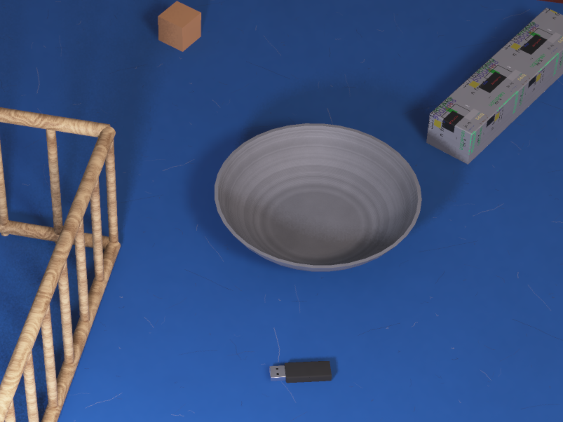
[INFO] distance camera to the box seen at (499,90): 1.65 m
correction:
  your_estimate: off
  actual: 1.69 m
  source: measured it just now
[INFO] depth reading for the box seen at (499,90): 1.69 m
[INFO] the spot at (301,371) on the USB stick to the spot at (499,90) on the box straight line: 0.37 m
